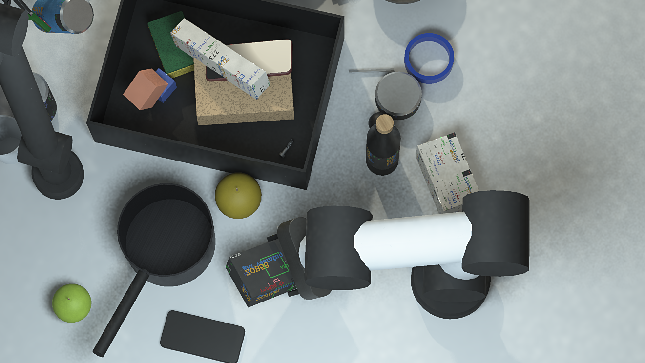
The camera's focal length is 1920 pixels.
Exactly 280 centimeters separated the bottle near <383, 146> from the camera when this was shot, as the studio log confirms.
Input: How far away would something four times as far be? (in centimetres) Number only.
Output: 1120
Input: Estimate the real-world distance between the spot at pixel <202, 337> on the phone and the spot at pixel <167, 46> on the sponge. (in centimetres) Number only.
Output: 45
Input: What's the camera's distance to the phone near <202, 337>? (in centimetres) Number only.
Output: 286
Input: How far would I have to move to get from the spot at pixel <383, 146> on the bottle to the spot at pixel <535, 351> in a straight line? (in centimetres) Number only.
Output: 38
